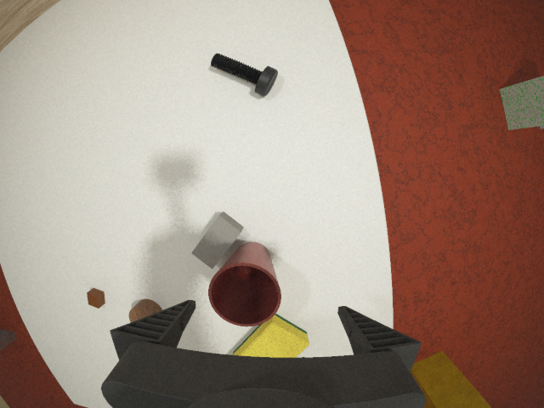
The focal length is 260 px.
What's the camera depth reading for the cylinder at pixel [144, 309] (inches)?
12.6 inches
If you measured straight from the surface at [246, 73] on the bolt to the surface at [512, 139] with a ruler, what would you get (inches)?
61.9 inches
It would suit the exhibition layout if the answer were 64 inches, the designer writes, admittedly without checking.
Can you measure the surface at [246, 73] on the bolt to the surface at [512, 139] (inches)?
61.9 inches
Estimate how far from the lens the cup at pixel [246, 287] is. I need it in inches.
11.9 inches
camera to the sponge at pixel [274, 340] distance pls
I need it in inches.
12.5 inches
